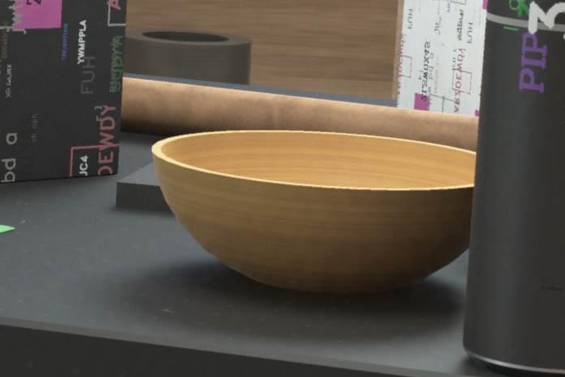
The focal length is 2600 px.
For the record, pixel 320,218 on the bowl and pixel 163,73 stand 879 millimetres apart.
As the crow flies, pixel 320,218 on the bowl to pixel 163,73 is 879 millimetres.
